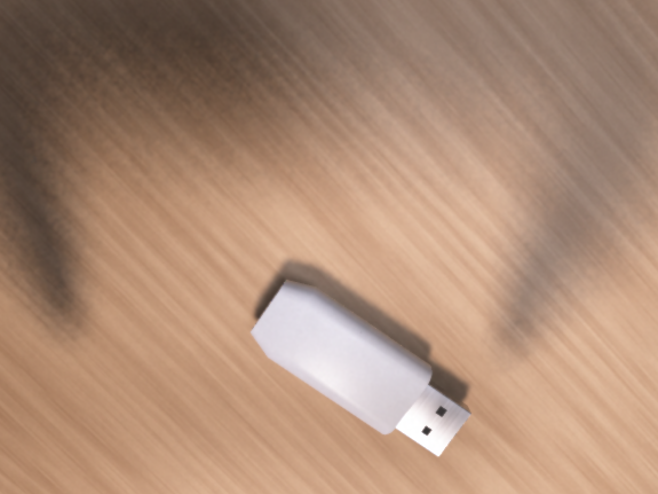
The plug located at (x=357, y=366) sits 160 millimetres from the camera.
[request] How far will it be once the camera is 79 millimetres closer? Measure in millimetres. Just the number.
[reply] 81
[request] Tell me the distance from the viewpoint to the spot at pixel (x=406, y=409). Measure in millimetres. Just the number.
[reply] 161
